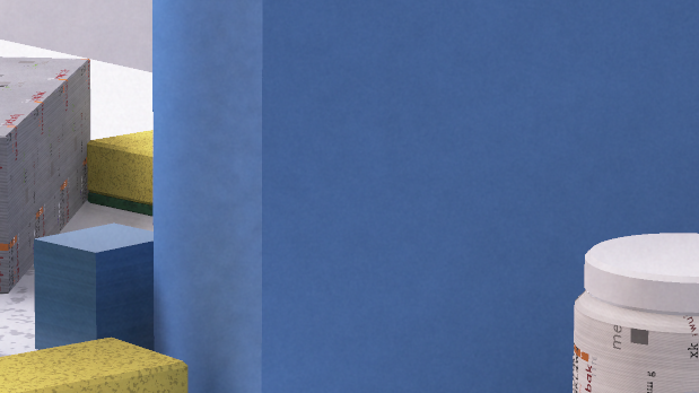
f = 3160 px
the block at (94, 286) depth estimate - 144.2cm
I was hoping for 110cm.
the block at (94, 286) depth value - 144.2cm
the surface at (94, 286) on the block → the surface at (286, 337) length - 20.1cm
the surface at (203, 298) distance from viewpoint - 135.7cm
